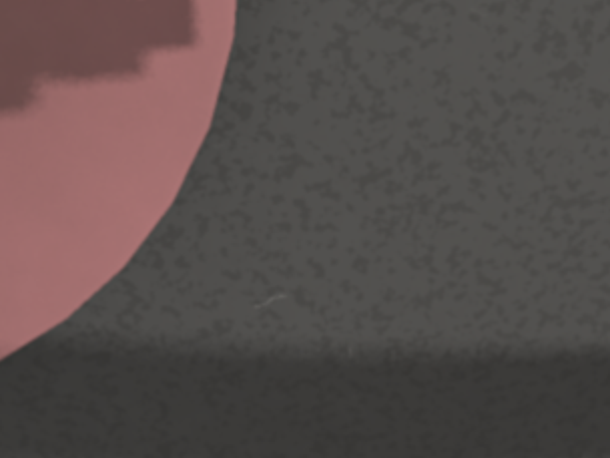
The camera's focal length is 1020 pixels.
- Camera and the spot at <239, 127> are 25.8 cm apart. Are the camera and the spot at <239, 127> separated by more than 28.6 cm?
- no
